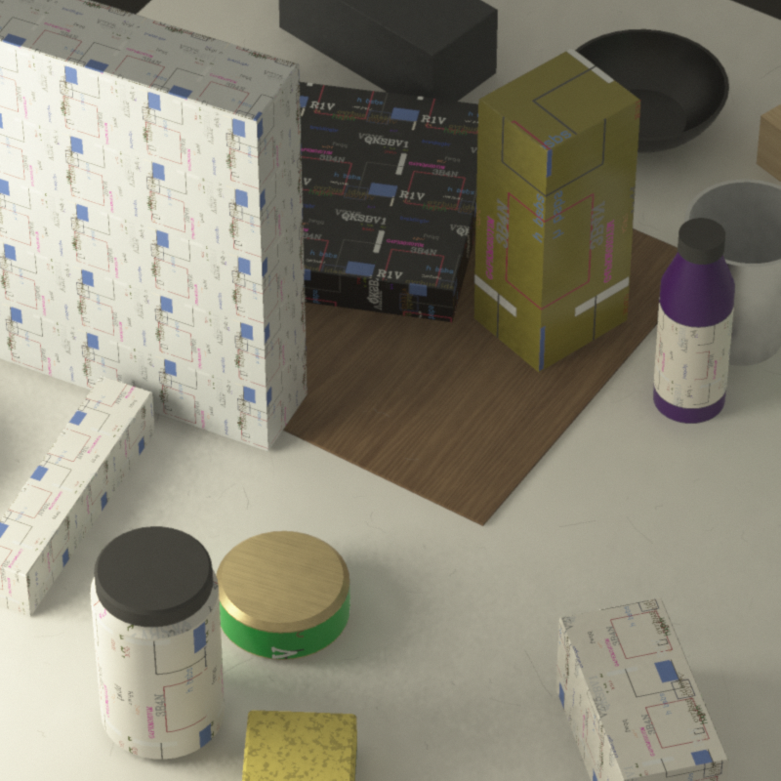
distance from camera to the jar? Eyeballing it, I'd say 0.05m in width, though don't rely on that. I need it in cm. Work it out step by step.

Actual size ≈ 7.6 cm
Edge pixels: (96, 647), (221, 637)
Size in pixels = √((221 − 96)² + (647 − 637)²) = 125 px
Focal length ≈ 3730 px
Distance = focal length × actual size ÷ size in pixels = 3730 × 7.6 ÷ 125 = 226.8 cm
